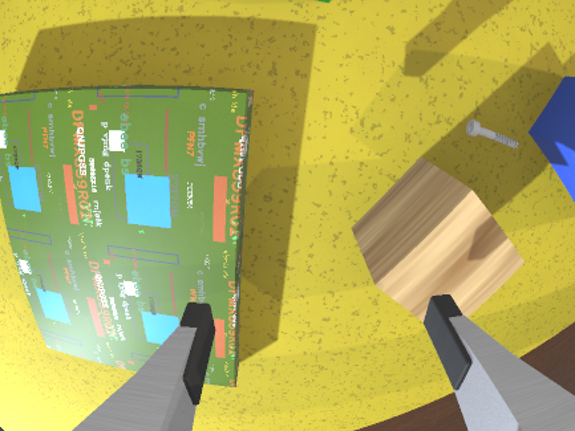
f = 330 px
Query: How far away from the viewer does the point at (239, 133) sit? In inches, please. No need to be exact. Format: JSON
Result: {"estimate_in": 5}
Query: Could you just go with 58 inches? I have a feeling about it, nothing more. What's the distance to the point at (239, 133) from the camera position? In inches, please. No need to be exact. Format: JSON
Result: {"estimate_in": 5}
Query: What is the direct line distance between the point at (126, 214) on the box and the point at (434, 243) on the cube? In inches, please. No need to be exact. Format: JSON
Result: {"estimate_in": 5}
